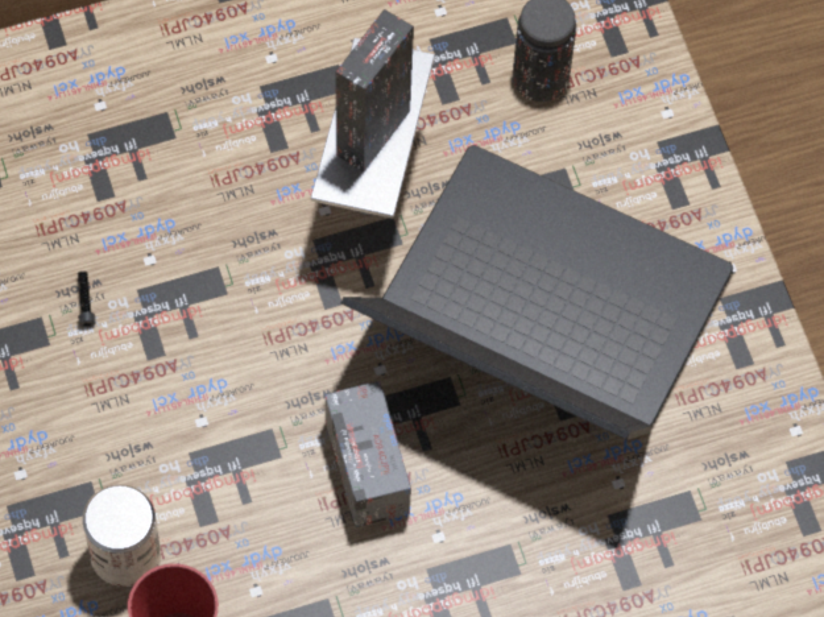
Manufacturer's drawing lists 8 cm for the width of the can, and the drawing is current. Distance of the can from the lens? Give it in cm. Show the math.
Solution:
Actual span = 8.0 cm (your figure)
Endpoints: (87, 542), (157, 528)
Apparent span = sqrt((157 - 87)^2 + (542 - 528)^2) = 71 px
Focal length ≈ 3050 px
Depth = focal length * actual span / apparent span = 3050 * 8.0 / 71 = 343.7 cm
